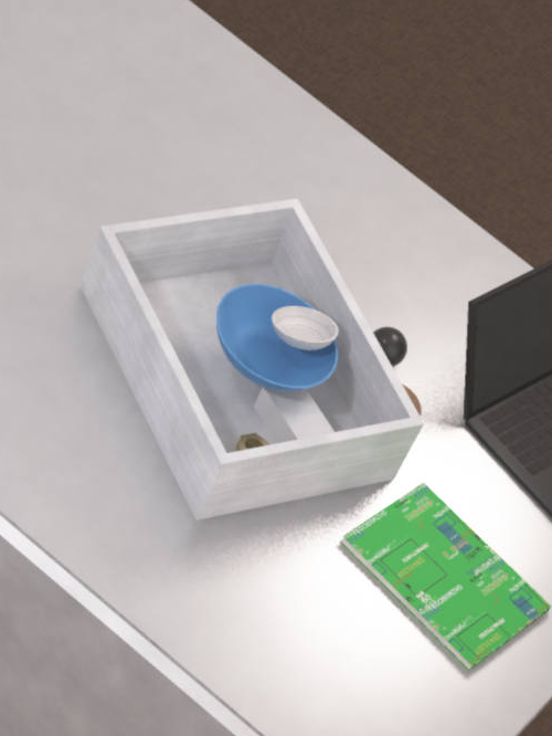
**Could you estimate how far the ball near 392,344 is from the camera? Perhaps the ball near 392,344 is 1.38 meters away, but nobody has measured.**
3.48 meters.

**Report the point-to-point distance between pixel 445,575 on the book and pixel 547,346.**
0.42 meters.

